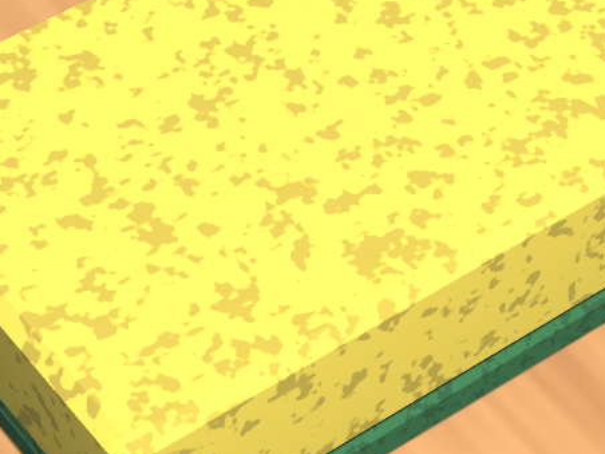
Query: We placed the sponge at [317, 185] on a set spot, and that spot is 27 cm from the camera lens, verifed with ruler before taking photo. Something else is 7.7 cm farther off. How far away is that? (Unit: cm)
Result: It works out to 34.7 cm.
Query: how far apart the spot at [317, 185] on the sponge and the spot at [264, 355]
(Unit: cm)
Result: It comes to 2.4 cm.
